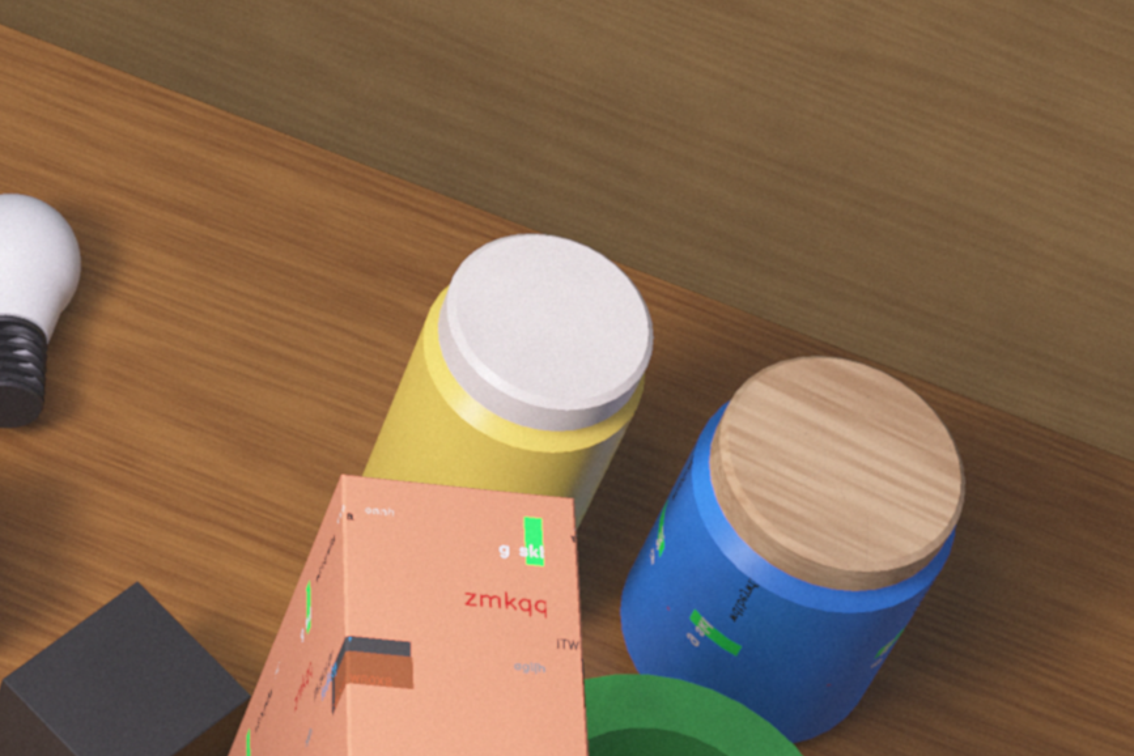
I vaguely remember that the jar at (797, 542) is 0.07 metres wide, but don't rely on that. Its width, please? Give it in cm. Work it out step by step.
Distance from the camera ≈ 133.2 cm
Endpoints: (678, 480), (919, 604)
Size in pixels = sqrt((919 - 678)^2 + (604 - 480)^2) = 271 px
Focal length ≈ 4520 px
Real size = distance from the camera * size in pixels / focal length = 133.2 * 271 / 4520 = 8.0 cm
